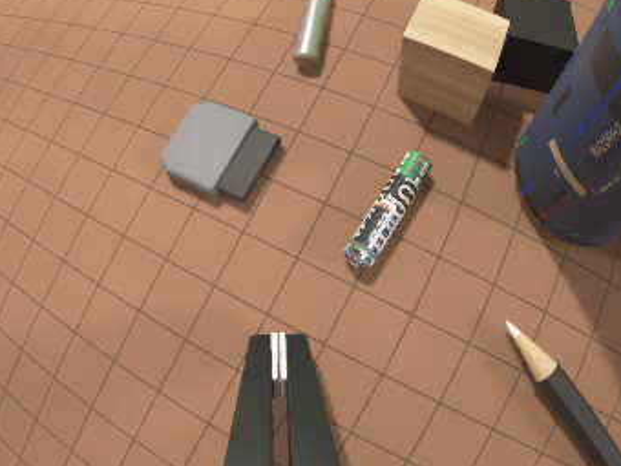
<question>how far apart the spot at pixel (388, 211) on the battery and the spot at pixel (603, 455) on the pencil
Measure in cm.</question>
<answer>Roughly 11.5 centimeters.</answer>
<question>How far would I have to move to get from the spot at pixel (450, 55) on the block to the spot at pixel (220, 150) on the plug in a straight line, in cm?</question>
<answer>Roughly 8.8 centimeters.</answer>
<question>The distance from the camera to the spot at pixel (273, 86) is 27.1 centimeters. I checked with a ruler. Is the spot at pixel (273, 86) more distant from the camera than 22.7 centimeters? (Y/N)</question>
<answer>Y.</answer>
